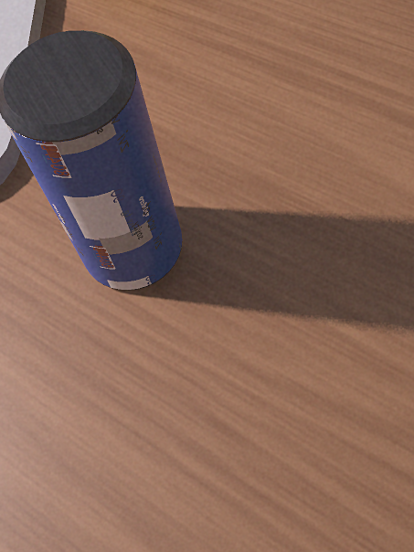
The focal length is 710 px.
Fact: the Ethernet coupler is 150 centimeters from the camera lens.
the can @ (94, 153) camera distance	25.4 centimeters
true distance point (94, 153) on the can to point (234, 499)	15.9 centimeters
